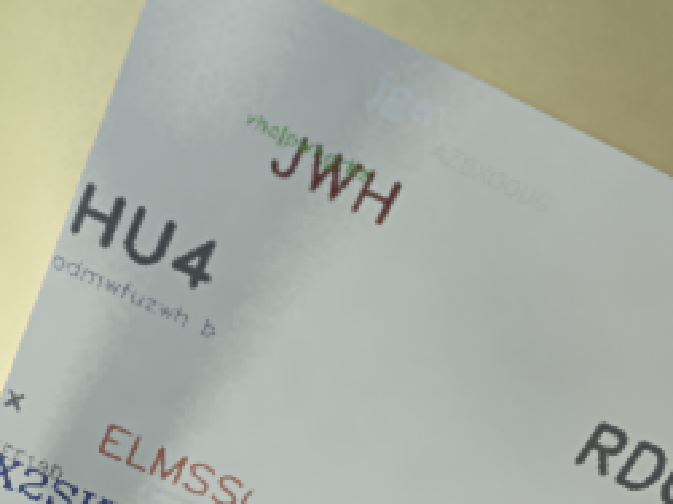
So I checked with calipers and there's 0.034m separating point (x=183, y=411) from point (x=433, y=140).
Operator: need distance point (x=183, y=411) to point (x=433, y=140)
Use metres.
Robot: 0.034m
